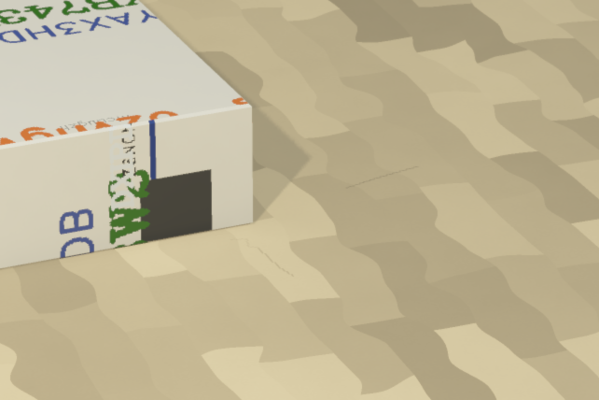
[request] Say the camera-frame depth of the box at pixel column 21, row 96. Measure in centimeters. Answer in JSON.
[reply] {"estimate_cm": 89.7}
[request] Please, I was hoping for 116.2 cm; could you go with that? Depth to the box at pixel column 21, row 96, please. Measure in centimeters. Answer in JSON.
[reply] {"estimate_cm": 89.7}
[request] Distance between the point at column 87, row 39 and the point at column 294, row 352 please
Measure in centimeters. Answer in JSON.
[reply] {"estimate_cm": 14.7}
